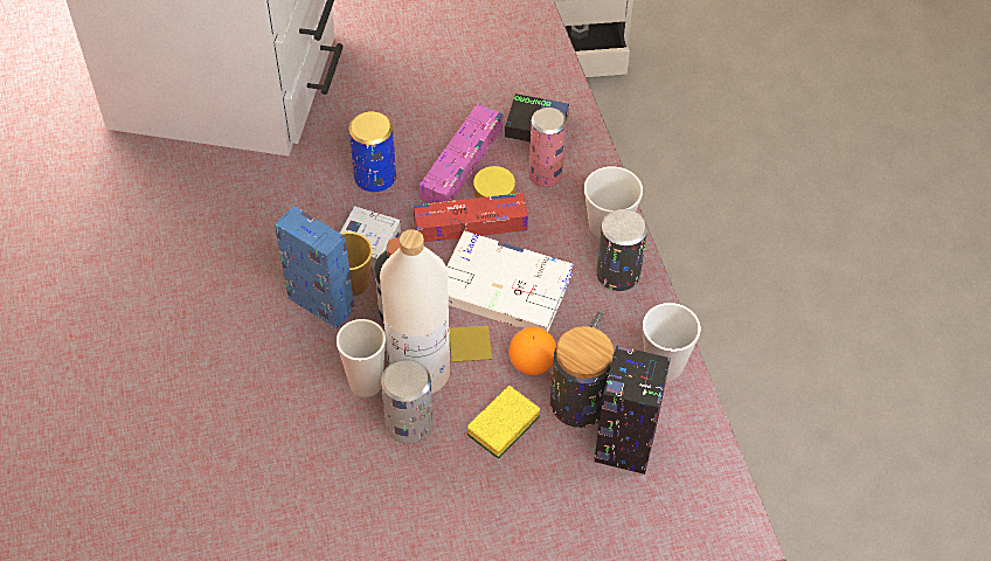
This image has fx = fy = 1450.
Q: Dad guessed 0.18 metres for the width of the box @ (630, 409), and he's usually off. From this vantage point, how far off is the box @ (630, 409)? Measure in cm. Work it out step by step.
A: Physical size ≈ 7.3 cm
Edges: (602, 403), (658, 415)
Apparent size = √((658 − 602)² + (415 − 403)²) = 57 px
Depth = focal length × physical size / apparent size = 1450 × 7.3 / 57 = 185.7 cm
